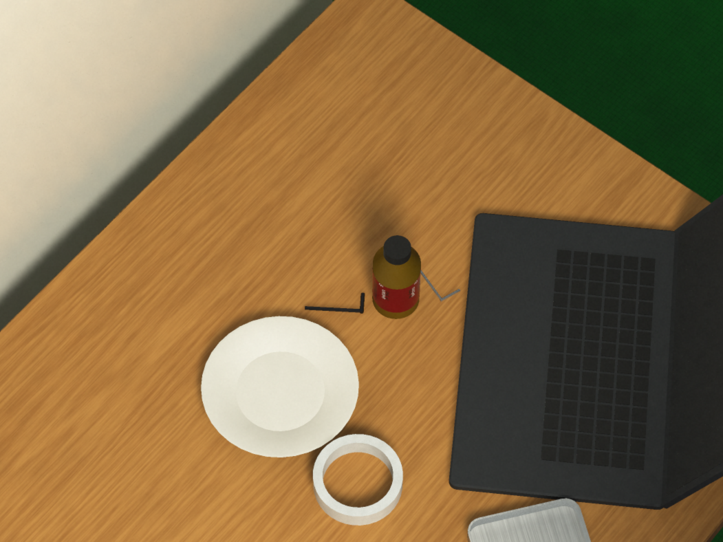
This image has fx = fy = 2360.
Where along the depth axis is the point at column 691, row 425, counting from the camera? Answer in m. Roughly 2.51 m.
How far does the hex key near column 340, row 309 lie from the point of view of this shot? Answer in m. 2.64 m.
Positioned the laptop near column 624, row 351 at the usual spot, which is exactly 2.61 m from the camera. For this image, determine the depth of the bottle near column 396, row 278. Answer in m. 2.57 m from the camera.
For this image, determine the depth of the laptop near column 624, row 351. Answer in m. You said it's 2.61 m.
